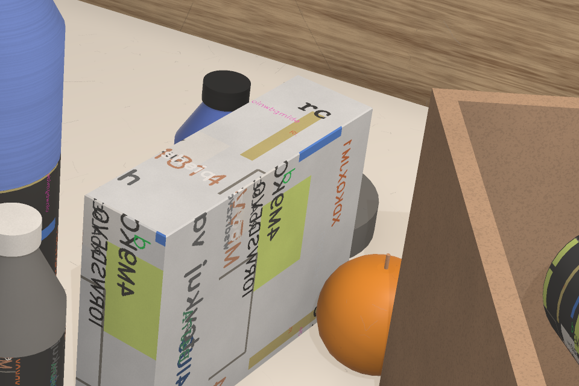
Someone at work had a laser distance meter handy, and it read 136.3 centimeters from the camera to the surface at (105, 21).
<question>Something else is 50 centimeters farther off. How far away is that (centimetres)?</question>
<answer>It works out to 186.3 centimeters.</answer>
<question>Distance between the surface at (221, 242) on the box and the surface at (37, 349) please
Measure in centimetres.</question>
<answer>I get 12.3 centimeters.</answer>
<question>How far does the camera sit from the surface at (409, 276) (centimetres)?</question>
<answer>88.8 centimeters from the camera.</answer>
